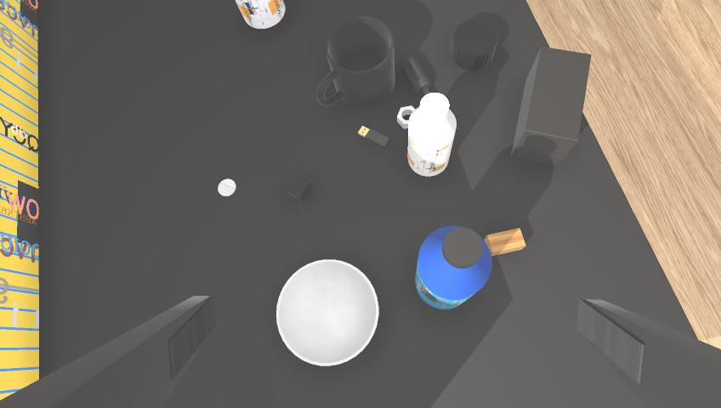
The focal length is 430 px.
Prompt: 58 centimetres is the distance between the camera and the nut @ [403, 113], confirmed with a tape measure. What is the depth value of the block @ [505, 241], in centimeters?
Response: 49.9

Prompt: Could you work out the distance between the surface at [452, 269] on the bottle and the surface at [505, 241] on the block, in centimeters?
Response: 17.8

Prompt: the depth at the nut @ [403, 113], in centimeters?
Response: 58

